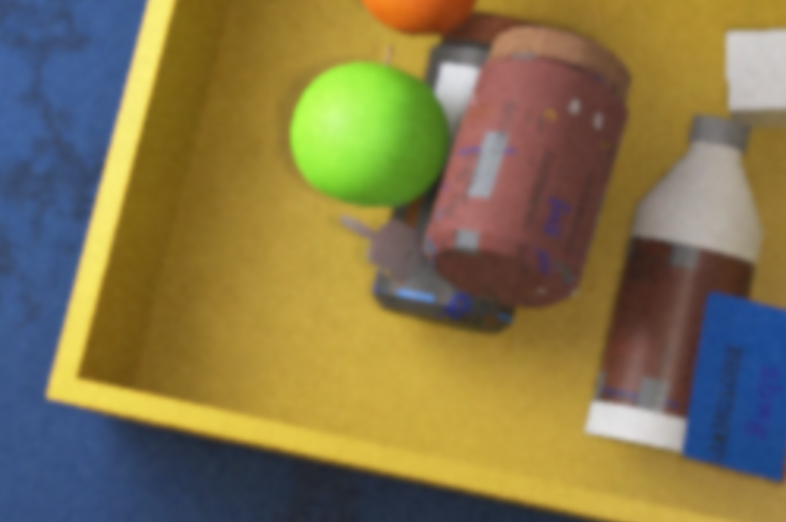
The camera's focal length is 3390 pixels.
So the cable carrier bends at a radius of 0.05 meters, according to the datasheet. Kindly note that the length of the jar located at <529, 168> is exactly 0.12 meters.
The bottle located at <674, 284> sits 1.5 meters from the camera.
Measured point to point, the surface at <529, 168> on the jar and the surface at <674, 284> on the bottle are 0.1 meters apart.
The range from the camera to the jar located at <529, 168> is 1.43 meters.
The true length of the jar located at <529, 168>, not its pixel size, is 0.12 meters.
